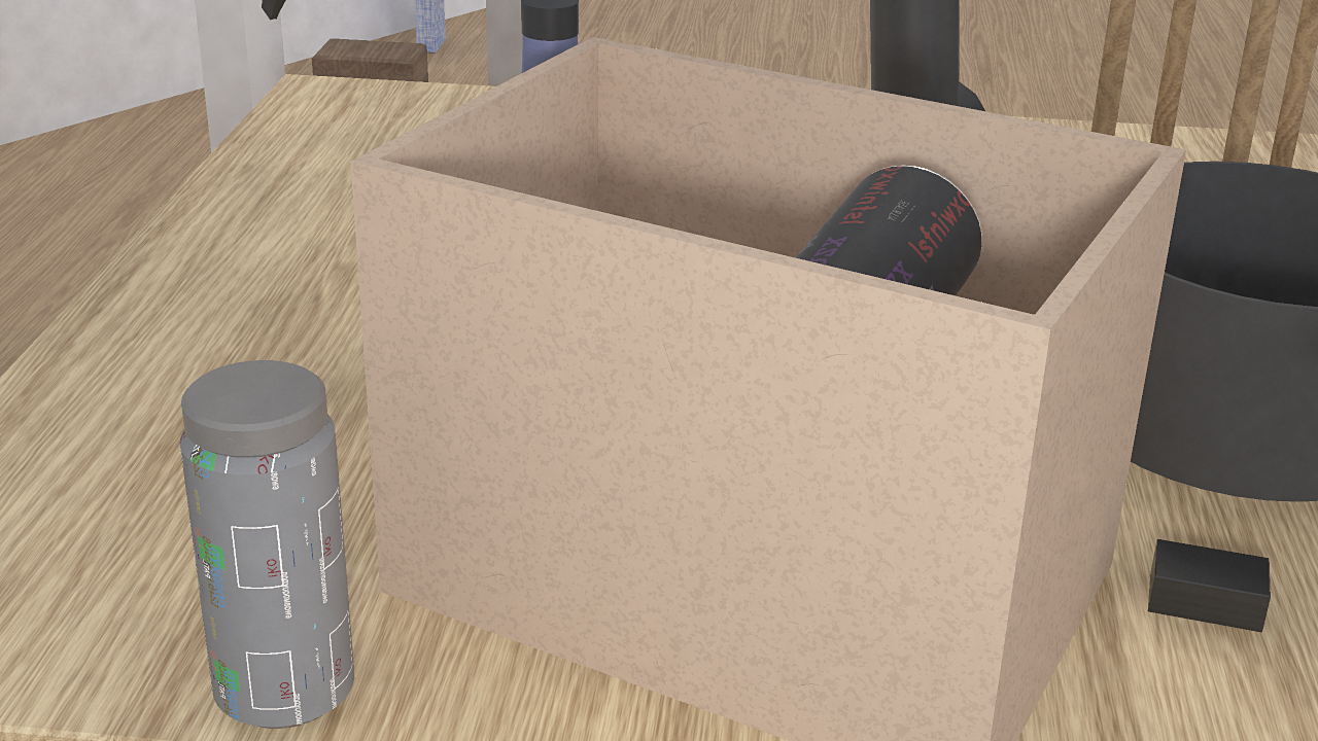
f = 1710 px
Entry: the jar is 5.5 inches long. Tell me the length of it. That's given as 5.5 inches.
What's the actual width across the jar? 2.1 inches wide.
